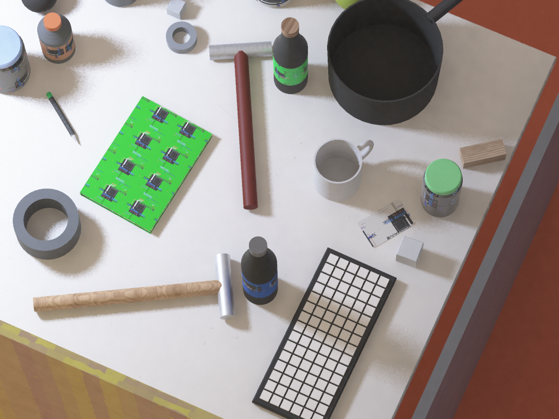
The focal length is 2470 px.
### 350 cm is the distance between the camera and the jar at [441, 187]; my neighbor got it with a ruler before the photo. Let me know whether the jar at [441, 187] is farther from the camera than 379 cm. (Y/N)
N.

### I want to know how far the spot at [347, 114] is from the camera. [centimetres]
365 cm.

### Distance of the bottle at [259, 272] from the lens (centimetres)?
343 cm.

